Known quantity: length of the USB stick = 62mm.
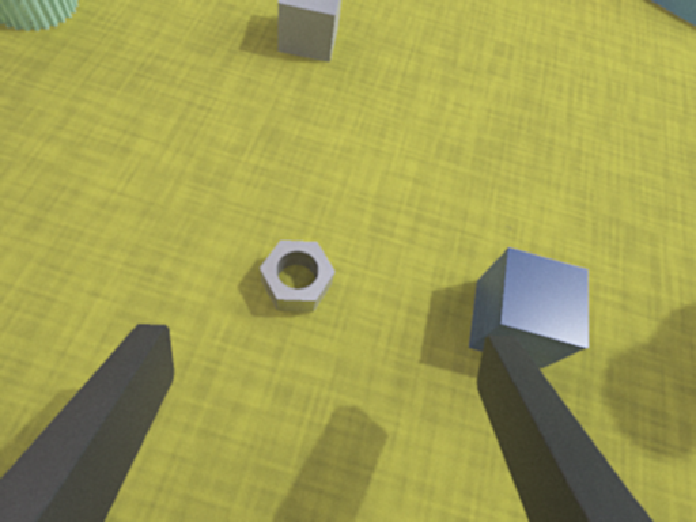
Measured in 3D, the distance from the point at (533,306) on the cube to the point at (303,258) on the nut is 69mm.
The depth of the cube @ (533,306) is 129mm.
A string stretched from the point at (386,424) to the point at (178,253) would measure 82mm.
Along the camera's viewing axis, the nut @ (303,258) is 147mm out.
